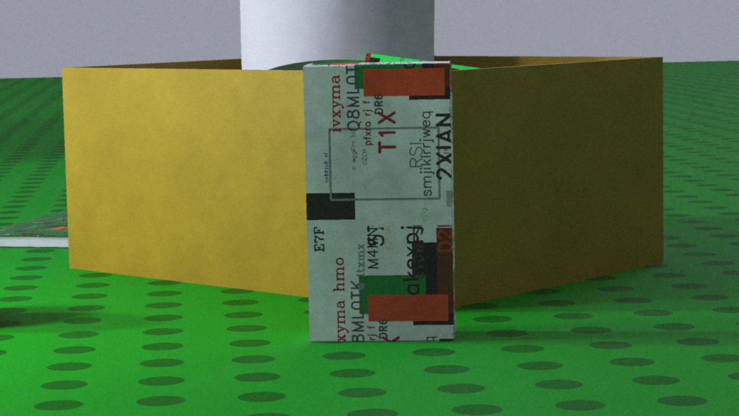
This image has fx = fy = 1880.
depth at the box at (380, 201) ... 1.21 meters
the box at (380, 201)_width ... 0.1 meters
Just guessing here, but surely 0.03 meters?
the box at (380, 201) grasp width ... 0.1 meters
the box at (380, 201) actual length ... 0.18 meters
